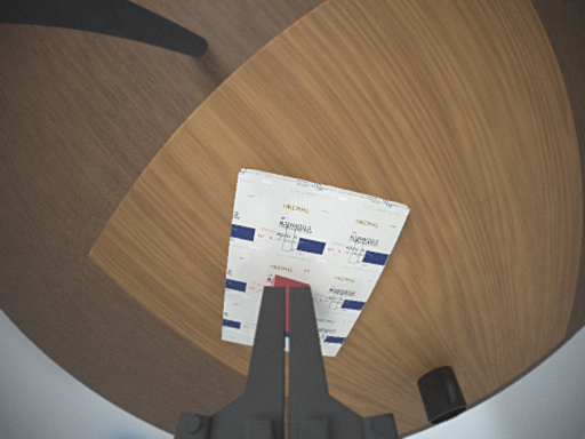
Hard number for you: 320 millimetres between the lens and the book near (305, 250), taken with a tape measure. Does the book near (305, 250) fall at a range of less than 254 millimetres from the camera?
No.
